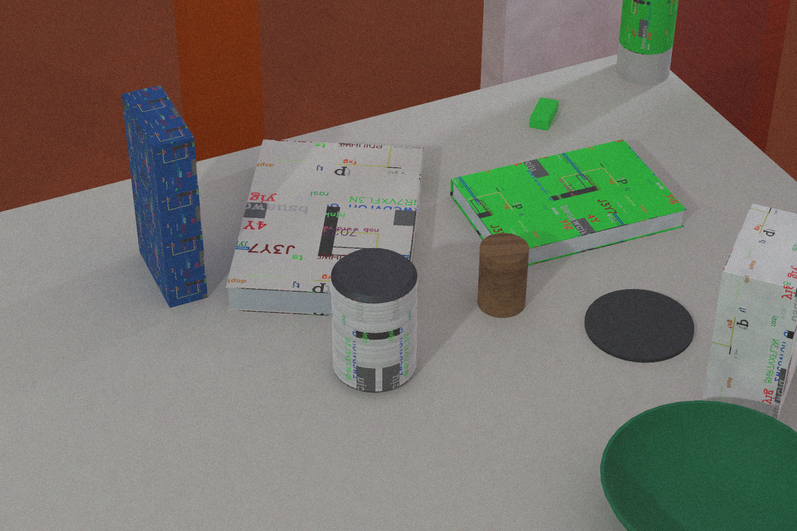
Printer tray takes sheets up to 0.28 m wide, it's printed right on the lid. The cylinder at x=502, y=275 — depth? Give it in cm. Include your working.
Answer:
Physical span ≈ 7.8 cm
Endpoints: (501, 317), (505, 233)
Apparent span = sqrt((505 - 501)^2 + (317 - 233)^2) = 84 px
Focal length ≈ 1690 px
Depth = focal length * physical span / apparent span = 1690 * 7.8 / 84 = 156.9 cm
